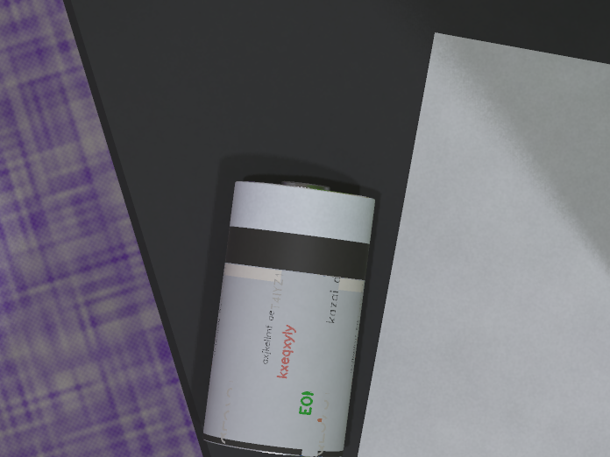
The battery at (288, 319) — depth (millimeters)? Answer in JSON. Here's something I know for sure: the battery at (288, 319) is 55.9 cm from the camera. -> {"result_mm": 559}
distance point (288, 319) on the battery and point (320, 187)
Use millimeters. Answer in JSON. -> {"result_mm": 33}
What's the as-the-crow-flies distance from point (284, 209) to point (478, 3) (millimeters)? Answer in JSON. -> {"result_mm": 76}
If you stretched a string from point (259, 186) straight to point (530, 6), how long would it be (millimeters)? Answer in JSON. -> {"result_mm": 83}
